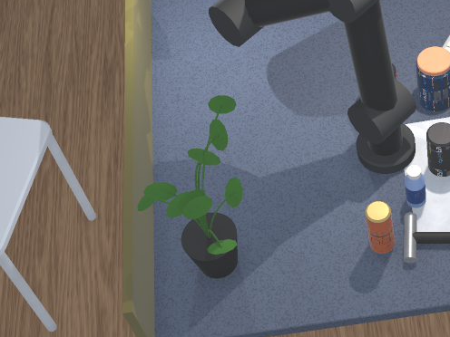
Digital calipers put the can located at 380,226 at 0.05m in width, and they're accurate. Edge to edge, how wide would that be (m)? 0.05m
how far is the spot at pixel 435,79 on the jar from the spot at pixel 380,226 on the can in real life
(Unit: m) About 0.39m
